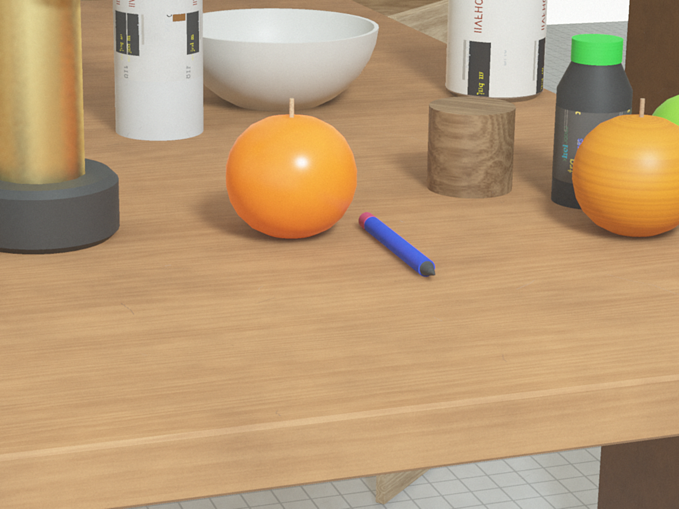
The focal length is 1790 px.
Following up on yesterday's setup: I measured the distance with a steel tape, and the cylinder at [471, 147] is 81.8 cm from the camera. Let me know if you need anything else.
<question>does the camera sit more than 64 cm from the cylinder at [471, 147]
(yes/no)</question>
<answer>Yes.</answer>
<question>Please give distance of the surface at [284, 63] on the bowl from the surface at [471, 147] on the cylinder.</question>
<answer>17.4 cm.</answer>
